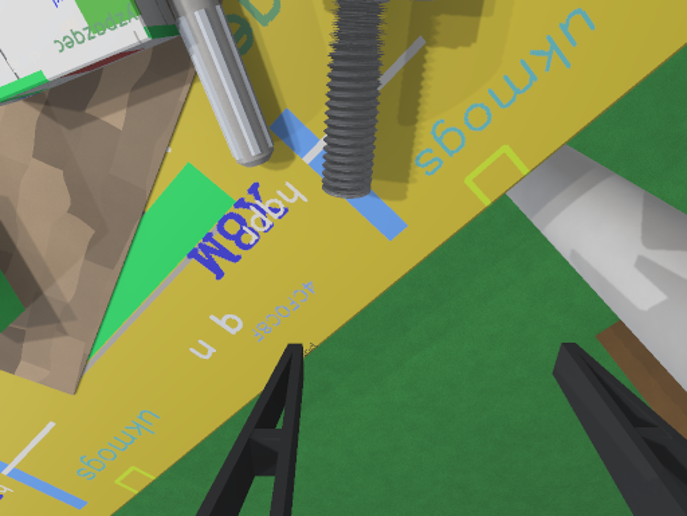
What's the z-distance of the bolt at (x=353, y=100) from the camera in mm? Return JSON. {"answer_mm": 152}
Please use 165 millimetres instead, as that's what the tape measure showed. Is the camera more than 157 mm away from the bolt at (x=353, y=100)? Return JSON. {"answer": true}
